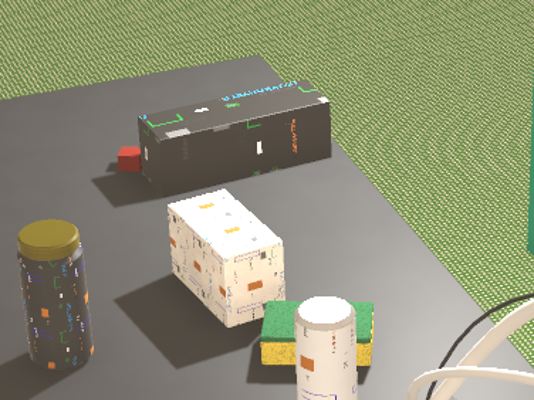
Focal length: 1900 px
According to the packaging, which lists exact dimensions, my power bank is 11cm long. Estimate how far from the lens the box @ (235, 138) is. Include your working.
Actual size ~ 21.9 cm
Edge pixels: (140, 159), (330, 116)
Apparent size = sqrt((330 - 140)**2 + (159 - 116)**2) = 195 px
Distance from the camera = focal length * actual size / apparent size = 1900 * 21.9 / 195 = 213.4 cm
